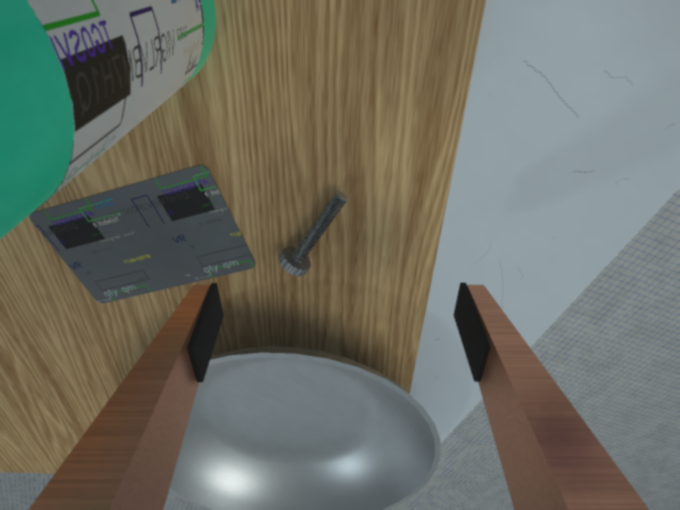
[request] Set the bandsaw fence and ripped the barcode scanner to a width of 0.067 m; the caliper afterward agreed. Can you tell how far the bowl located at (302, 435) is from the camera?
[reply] Looks like 0.28 m.
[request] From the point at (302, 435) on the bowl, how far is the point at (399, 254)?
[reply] Roughly 0.15 m in a straight line.
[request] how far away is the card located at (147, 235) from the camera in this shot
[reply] About 0.19 m from the camera.
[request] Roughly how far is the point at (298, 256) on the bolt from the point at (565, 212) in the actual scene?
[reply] The distance is about 0.12 m.
